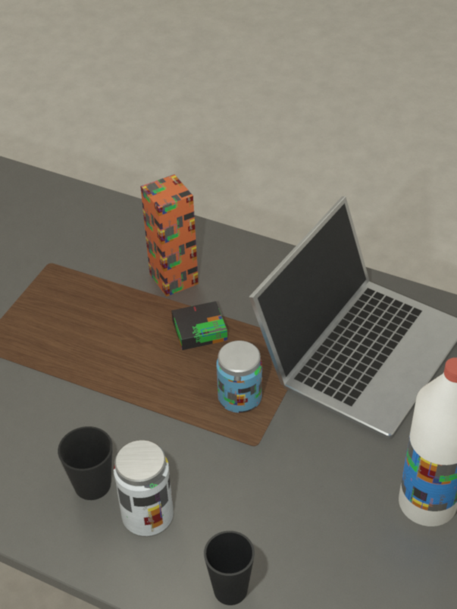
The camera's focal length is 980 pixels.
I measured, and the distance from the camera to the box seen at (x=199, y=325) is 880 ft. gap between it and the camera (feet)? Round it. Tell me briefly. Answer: 880 ft can't be right. It looks like about 6 ft.
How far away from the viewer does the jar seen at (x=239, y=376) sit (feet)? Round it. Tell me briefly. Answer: I'd say 5 ft.
